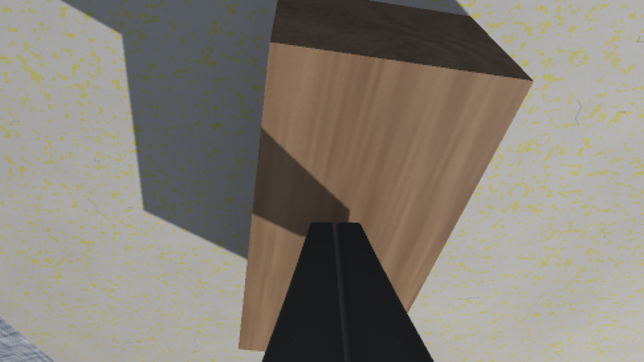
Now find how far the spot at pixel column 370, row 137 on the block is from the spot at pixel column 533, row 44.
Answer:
6.7 centimetres.
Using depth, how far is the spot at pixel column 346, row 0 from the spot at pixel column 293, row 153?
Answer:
4.7 centimetres.
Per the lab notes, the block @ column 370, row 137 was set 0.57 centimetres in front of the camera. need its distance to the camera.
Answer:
0.57 centimetres can't be right. It looks like about 9.5 centimetres.
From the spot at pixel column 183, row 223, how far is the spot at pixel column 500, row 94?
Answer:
12.8 centimetres.
